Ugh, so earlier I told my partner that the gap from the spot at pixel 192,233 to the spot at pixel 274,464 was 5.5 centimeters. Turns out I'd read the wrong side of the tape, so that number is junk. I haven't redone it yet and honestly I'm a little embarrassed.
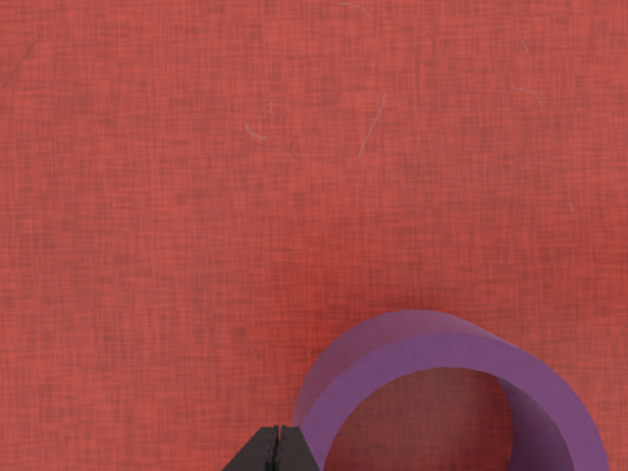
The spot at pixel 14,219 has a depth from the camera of 19.9 centimeters.
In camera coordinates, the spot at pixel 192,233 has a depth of 19.9 centimeters.
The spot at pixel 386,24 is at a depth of 20 centimeters.
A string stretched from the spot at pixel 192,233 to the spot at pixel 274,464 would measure 10.4 centimeters.
